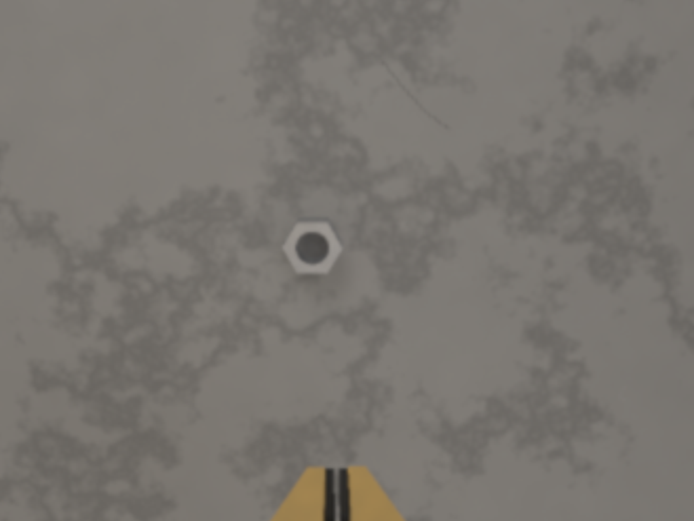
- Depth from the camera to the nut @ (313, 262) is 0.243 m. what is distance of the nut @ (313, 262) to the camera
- 0.243 m
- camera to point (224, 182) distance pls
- About 0.243 m
